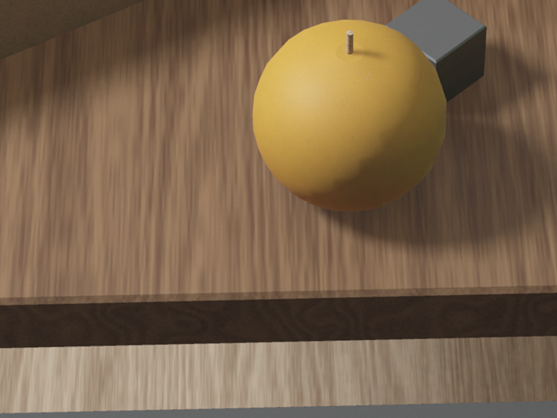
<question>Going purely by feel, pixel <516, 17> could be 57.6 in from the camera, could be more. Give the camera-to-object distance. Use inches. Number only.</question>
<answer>41.8</answer>
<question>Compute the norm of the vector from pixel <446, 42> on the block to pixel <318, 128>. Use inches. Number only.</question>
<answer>3.6</answer>
